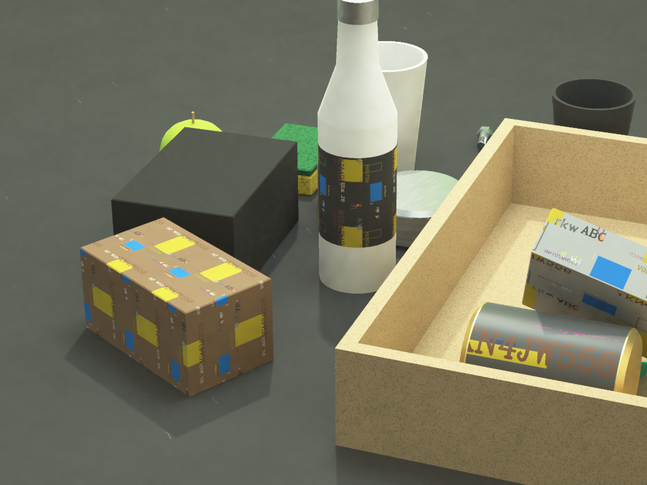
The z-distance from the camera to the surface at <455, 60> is 179.4 centimeters.
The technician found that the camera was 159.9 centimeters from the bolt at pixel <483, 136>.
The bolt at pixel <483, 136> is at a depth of 159.9 centimeters.
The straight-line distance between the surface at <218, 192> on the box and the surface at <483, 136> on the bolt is 33.7 centimeters.
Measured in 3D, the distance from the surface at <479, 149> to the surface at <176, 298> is 46.7 centimeters.
